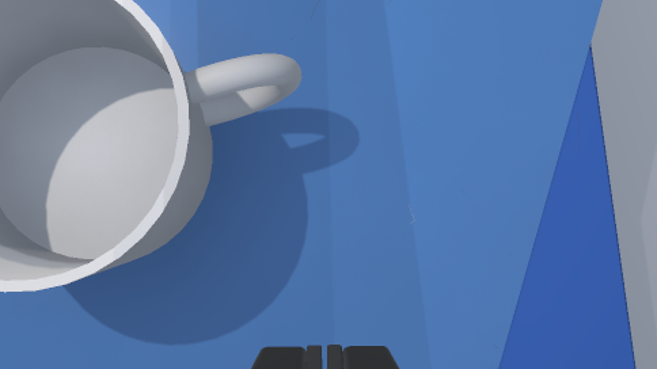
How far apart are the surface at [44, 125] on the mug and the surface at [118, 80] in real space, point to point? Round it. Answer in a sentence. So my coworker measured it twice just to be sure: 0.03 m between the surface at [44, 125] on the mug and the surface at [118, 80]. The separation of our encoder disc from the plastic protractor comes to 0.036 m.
The stated value is 0.03 m.
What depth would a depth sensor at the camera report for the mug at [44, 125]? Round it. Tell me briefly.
0.21 m from the camera.
